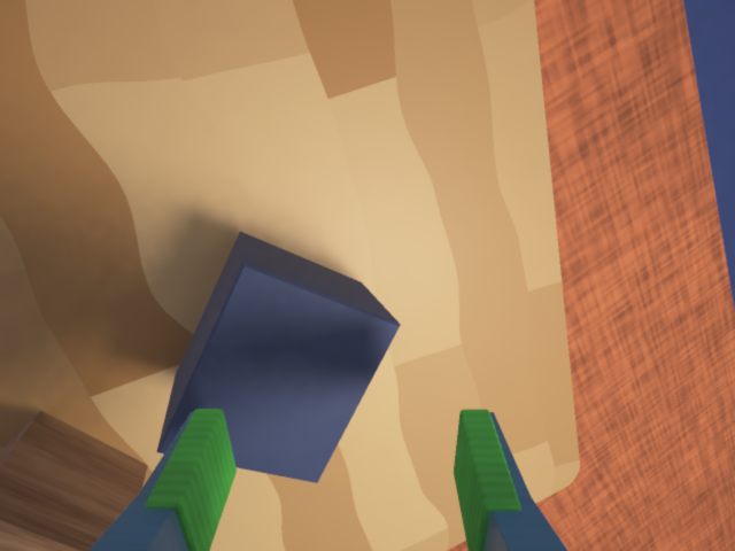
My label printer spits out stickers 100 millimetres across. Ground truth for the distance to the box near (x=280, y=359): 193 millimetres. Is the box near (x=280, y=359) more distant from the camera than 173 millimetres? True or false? True.
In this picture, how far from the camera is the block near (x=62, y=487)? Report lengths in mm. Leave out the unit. 210
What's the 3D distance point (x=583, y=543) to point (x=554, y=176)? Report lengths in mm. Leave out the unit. 385
